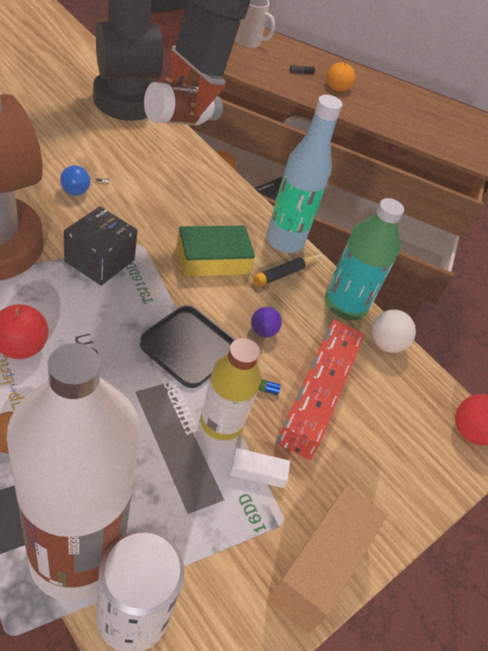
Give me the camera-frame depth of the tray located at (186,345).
0.793 m
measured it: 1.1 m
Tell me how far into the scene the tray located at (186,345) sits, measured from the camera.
1.1 m
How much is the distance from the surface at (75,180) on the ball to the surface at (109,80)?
0.351 m
